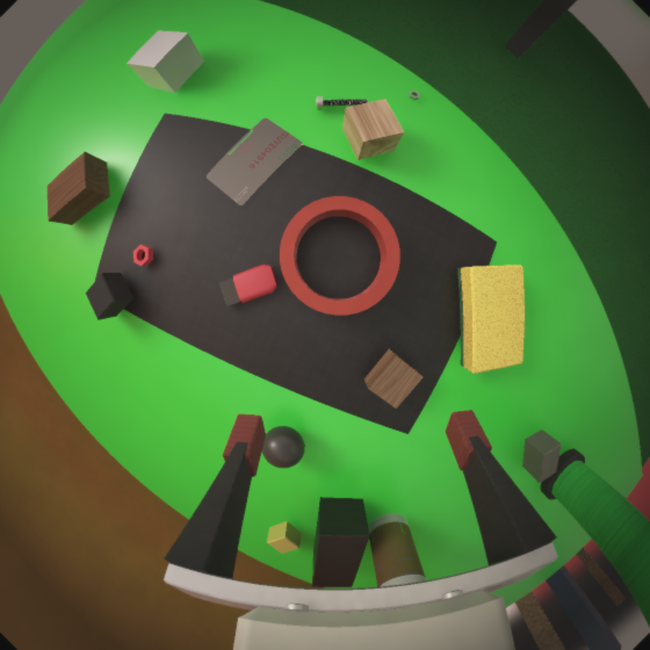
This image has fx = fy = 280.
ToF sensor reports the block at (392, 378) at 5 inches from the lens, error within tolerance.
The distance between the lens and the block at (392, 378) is 5 inches.
